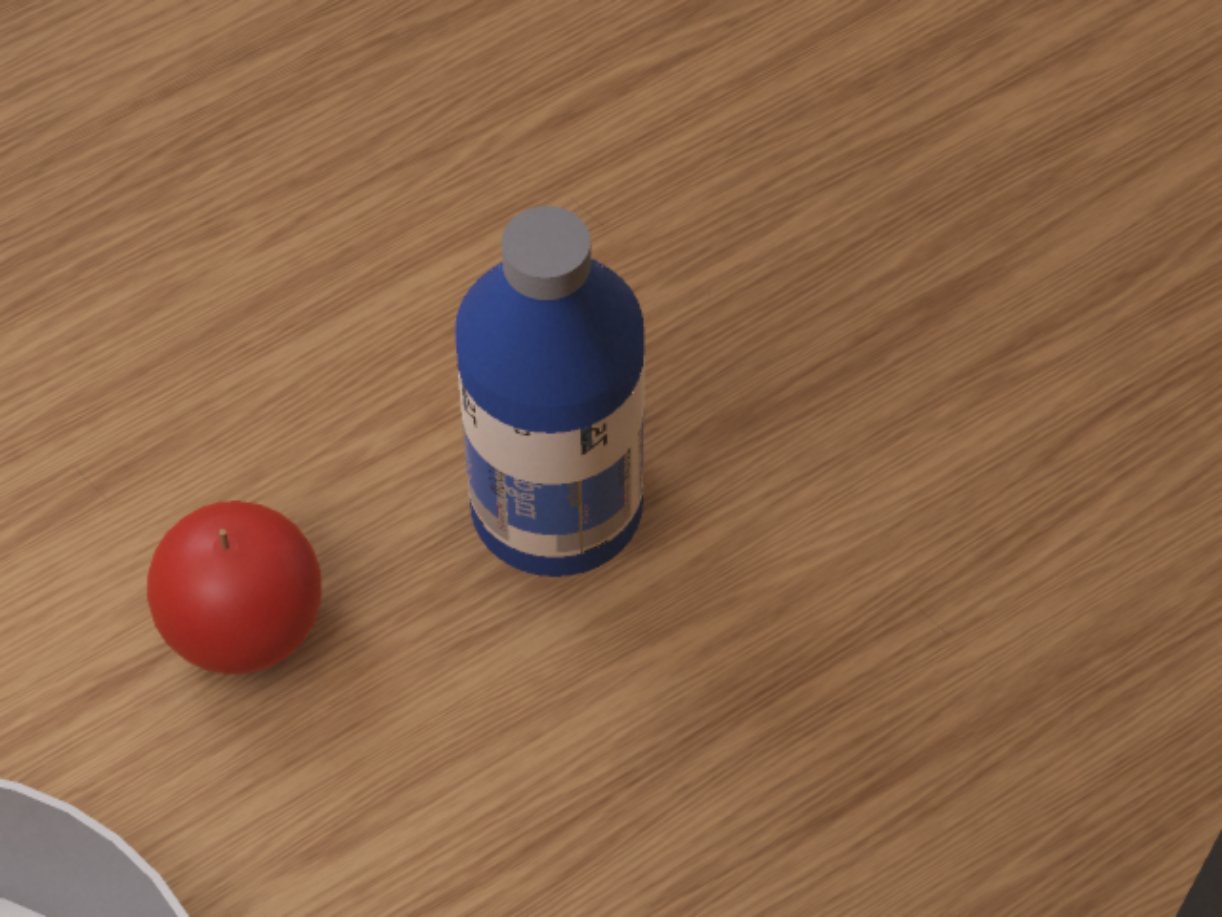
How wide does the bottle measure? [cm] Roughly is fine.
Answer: About 6 cm across.
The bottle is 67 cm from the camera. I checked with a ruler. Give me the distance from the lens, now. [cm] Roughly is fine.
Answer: 67 cm.
